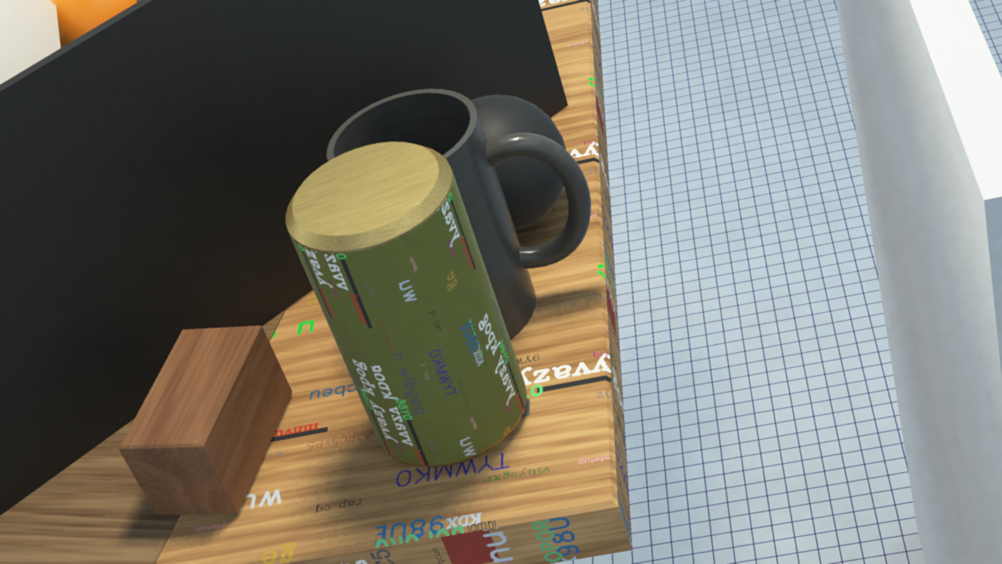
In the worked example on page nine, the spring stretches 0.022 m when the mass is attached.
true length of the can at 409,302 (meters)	0.133
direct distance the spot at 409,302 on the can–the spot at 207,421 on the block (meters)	0.111
